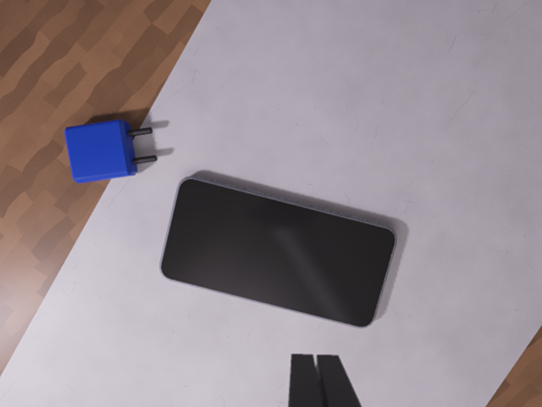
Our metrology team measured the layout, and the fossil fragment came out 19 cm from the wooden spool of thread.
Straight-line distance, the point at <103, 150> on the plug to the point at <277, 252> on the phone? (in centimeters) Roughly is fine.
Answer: Roughly 14 cm
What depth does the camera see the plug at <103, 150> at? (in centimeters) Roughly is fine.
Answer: Roughly 23 cm
